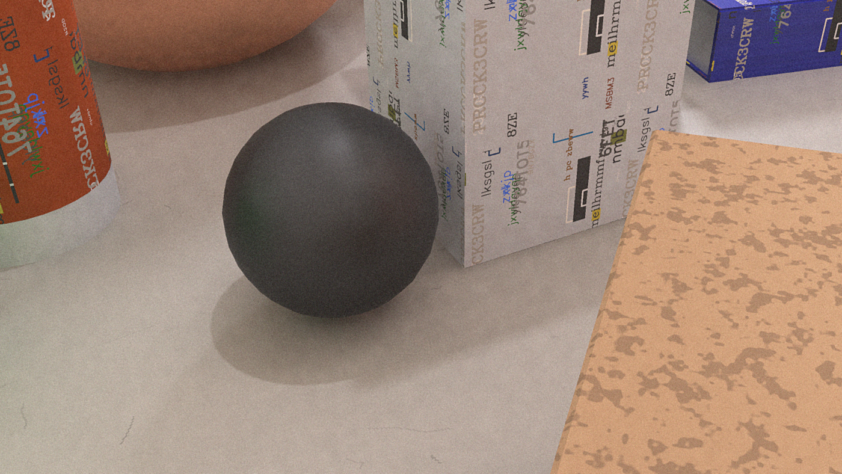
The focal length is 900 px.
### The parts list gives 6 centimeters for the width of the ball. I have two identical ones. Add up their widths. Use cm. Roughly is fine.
Going by the figure you gave, it's 12 centimeters.

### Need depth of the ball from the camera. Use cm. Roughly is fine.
23 centimeters.

